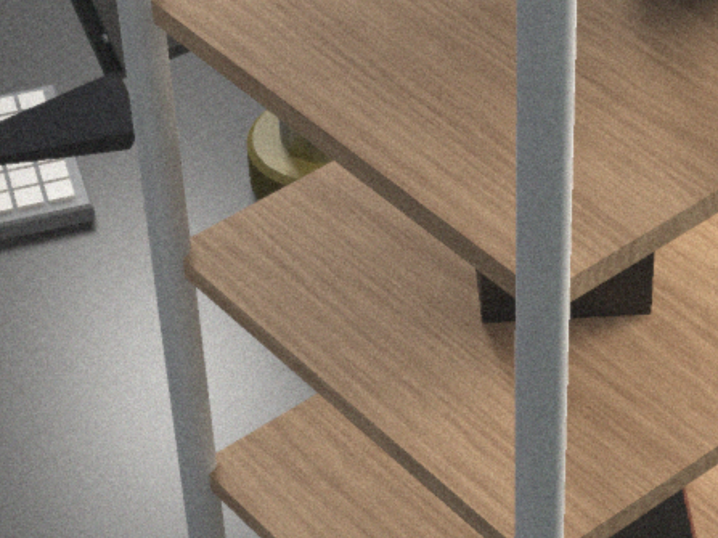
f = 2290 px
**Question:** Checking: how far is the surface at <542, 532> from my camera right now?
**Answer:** 79.6 cm

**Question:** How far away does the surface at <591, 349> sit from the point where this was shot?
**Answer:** 90.2 cm

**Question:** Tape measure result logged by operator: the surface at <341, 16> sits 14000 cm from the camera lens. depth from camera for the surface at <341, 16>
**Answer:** About 85.2 cm, going by the photo. Is 14000 cm a typo?

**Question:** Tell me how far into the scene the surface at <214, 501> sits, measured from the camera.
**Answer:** 105.3 cm

